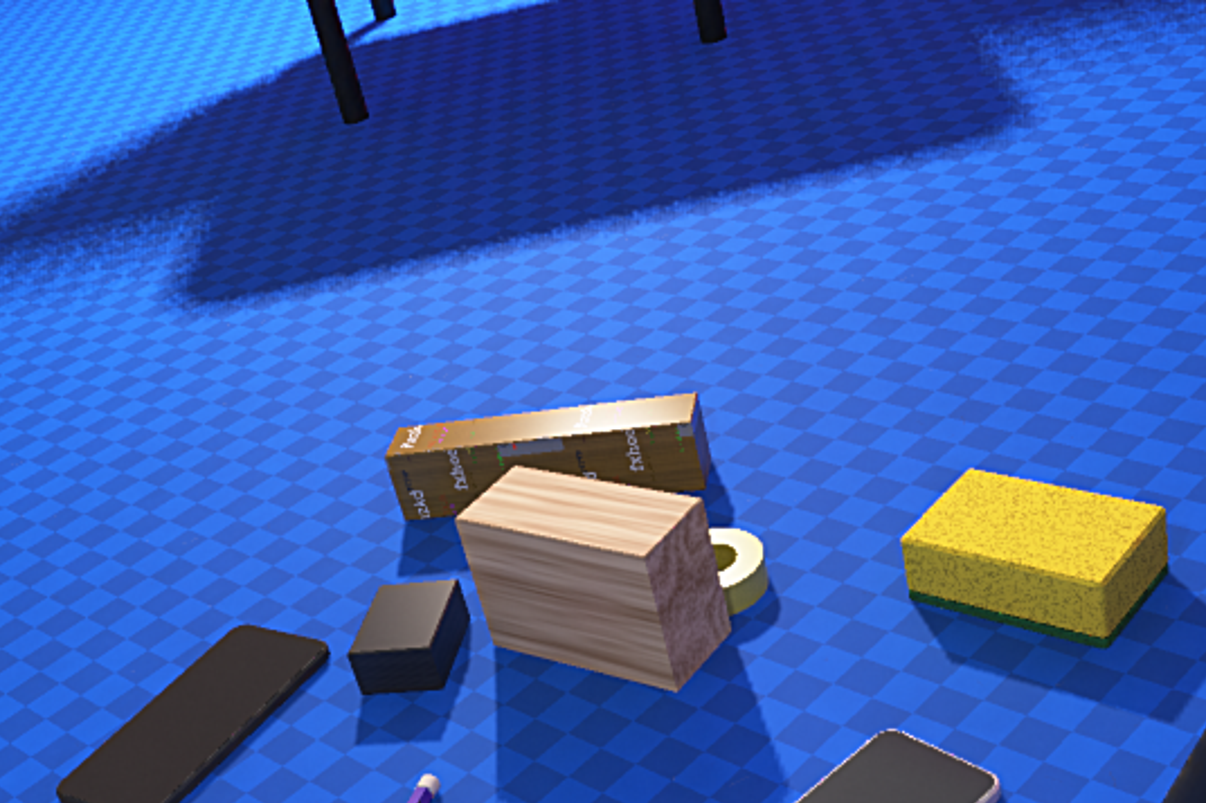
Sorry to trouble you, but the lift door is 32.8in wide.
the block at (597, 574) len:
5.4in
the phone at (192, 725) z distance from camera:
37.3in
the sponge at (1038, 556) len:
5in
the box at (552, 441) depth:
41.3in
